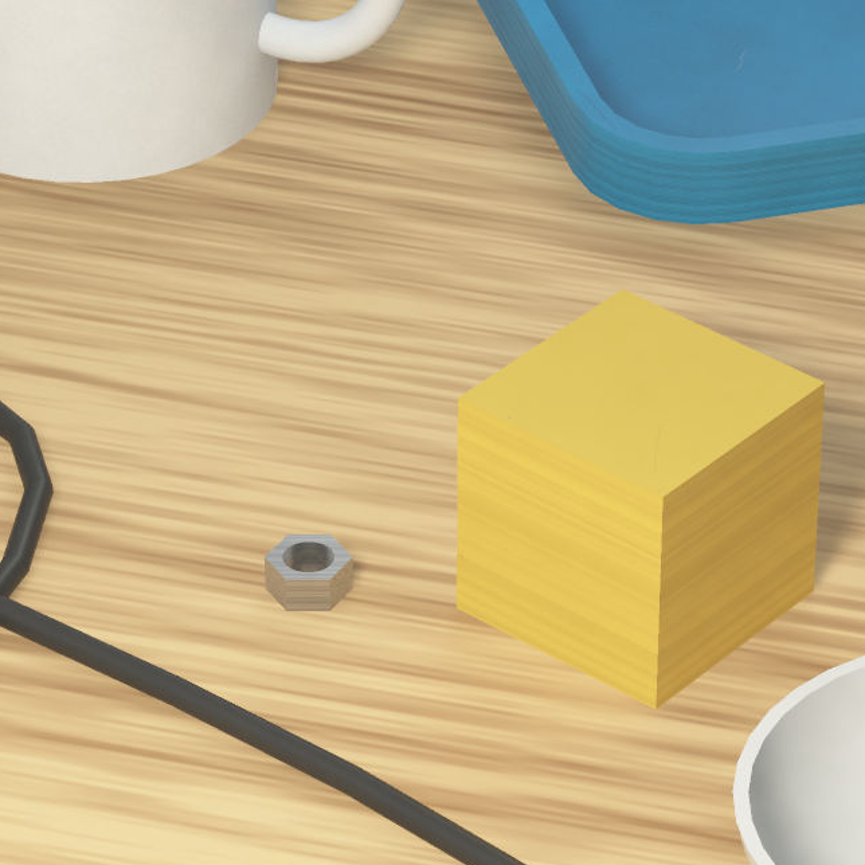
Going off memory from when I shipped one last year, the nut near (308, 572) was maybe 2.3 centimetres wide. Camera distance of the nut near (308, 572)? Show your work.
Real span ≈ 1.8 cm
Endpoints: (265, 572), (352, 572)
Span in pixels = 352 - 265 = 87 px
Focal length ≈ 5290 px
Distance = focal length · real span / span in pixels = 5290 · 1.8 / 87 = 109.4 cm
